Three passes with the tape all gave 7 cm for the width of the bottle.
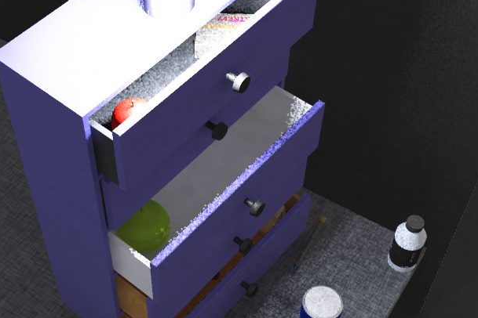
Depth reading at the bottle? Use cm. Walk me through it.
Real size = 7.0 cm (as stated)
Edge pixels: (393, 238), (421, 248)
Apparent size = √((421 - 393)² + (248 - 238)²) = 30 px
Focal length ≈ 820 px
Depth = focal length × real size / apparent size = 820 × 7.0 / 30 = 191.3 cm
